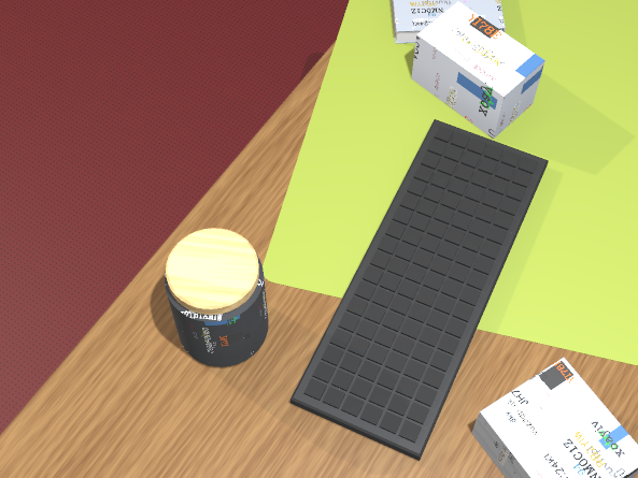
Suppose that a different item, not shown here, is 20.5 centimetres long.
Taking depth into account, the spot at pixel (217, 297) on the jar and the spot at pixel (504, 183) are 35.2 centimetres apart.
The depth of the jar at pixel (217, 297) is 86.6 centimetres.
